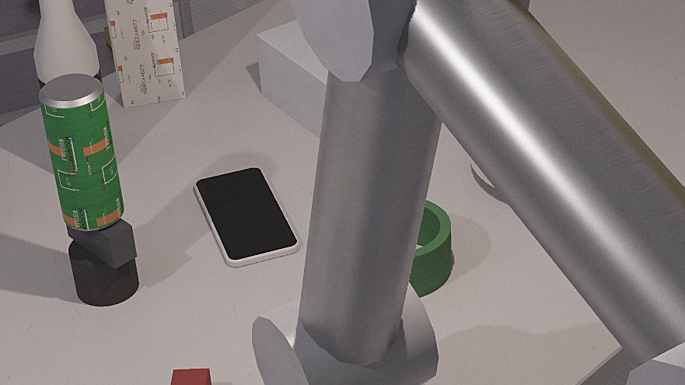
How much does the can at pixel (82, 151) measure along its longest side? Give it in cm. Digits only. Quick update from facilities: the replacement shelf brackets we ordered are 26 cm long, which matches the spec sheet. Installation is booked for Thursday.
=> 14
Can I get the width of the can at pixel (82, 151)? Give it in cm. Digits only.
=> 5
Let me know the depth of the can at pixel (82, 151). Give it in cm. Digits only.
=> 122
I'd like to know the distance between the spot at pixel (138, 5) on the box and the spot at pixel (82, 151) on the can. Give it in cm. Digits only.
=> 35
